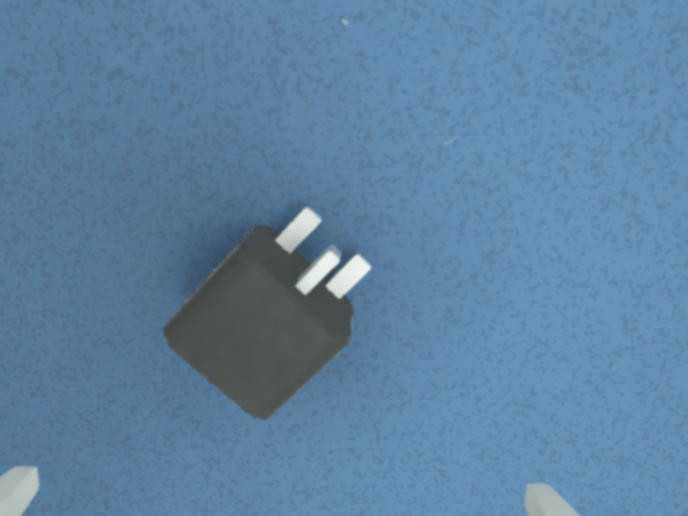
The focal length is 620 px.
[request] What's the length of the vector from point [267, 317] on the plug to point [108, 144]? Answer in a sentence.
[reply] The 3D distance between point [267, 317] on the plug and point [108, 144] comes to 3.2 in.
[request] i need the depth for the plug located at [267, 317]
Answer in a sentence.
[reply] The plug located at [267, 317] sits 6.9 in from the camera.
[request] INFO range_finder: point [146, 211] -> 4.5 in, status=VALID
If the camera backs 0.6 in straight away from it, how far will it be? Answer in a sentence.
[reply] It works out to 5.1 in.
